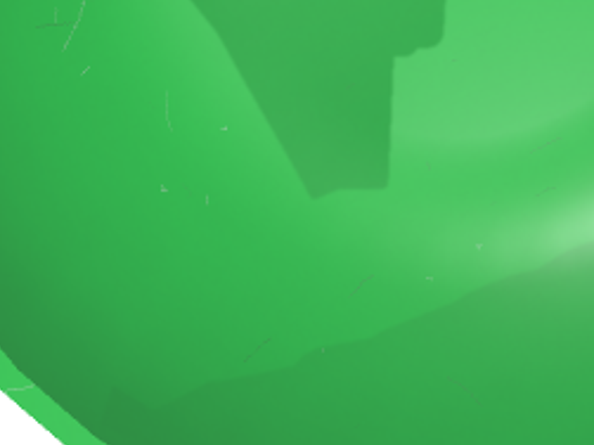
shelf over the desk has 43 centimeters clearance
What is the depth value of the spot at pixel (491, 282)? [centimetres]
The camera is 15.9 centimeters from the spot at pixel (491, 282).
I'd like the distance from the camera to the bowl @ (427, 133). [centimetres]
The bowl @ (427, 133) sits about 15.6 centimeters away.
